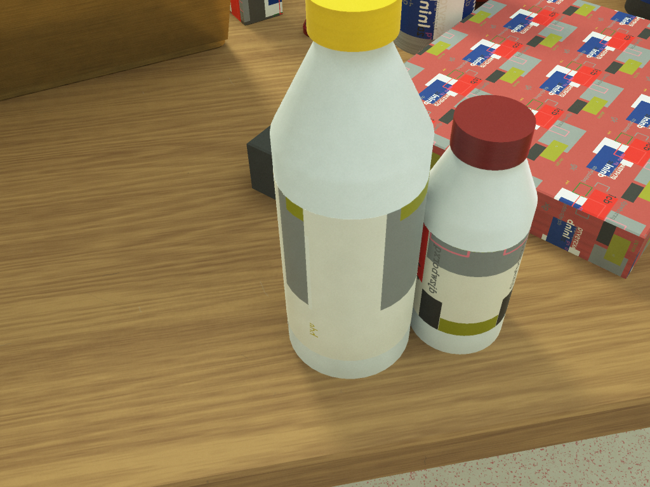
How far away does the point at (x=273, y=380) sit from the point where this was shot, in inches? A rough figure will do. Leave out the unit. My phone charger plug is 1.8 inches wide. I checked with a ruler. 12
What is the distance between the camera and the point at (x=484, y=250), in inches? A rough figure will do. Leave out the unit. 10
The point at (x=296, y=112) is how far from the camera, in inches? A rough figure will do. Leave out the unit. 9
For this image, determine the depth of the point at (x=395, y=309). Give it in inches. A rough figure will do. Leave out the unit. 11
